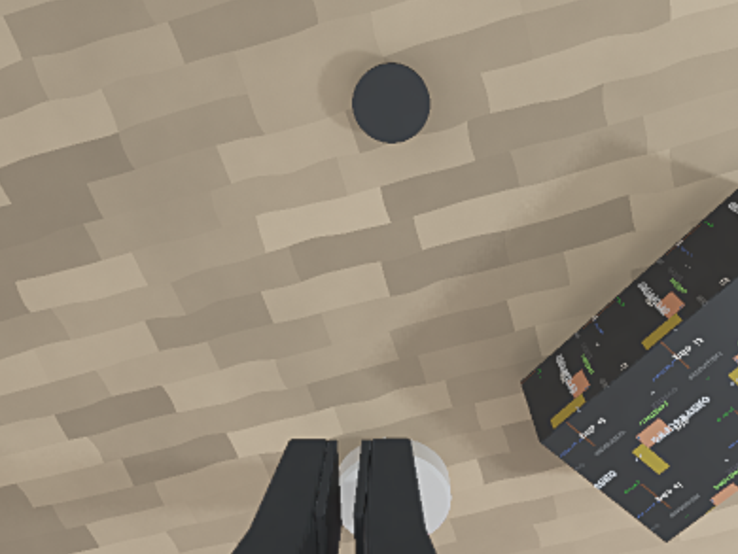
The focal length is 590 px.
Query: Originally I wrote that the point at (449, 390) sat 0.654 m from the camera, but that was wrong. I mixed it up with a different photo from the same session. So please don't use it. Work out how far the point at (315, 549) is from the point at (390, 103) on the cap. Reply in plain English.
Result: Just about 0.296 m.
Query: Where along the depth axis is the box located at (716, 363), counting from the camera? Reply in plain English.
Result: 0.339 m from the camera.
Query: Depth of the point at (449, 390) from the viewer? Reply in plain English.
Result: Maybe 0.438 m.
